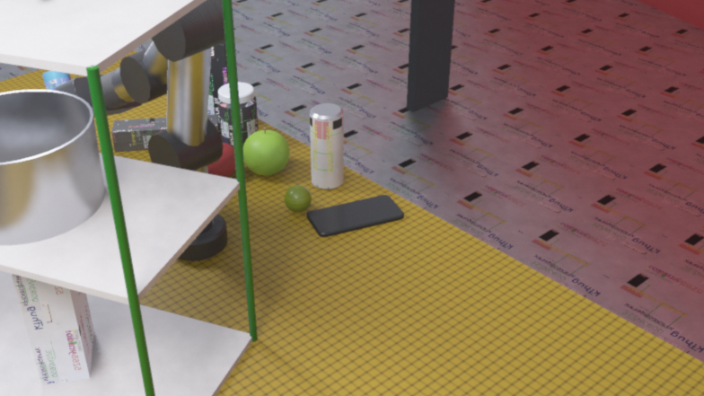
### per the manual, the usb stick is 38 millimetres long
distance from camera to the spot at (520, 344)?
1062 millimetres

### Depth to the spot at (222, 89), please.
1447 millimetres

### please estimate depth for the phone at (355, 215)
1291 millimetres

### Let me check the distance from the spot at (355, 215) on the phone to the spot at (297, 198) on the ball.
92 millimetres

